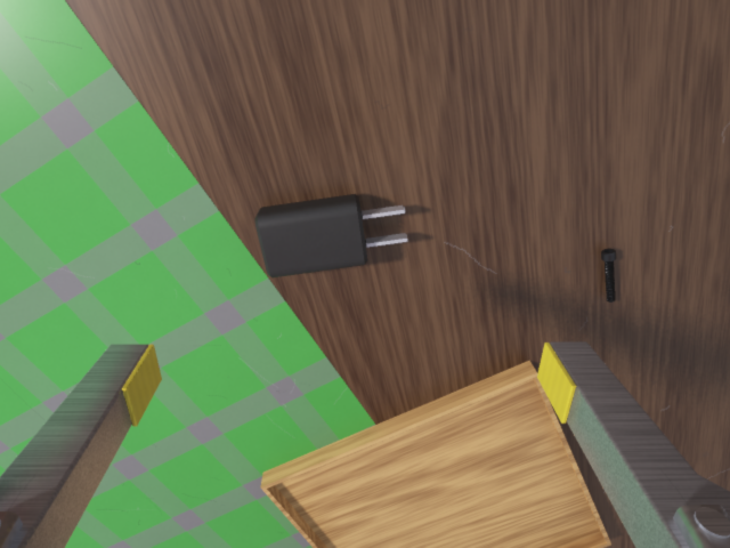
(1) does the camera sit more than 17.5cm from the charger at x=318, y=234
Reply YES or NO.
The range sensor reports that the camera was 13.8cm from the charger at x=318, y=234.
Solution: NO
